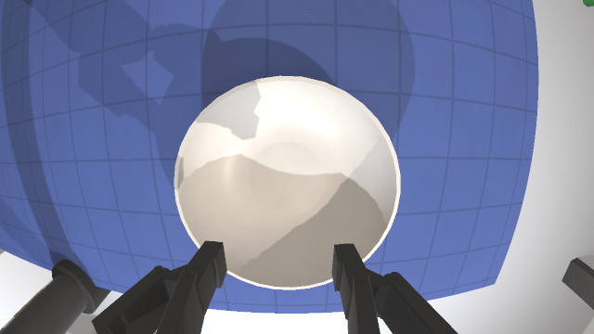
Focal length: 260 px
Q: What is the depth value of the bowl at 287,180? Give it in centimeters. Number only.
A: 21.6
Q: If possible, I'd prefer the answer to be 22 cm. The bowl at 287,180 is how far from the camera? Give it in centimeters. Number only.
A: 21.6
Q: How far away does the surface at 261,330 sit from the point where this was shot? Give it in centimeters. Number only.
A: 106.2
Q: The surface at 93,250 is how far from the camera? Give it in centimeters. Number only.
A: 24.3
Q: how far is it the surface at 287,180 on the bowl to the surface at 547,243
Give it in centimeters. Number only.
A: 175.4
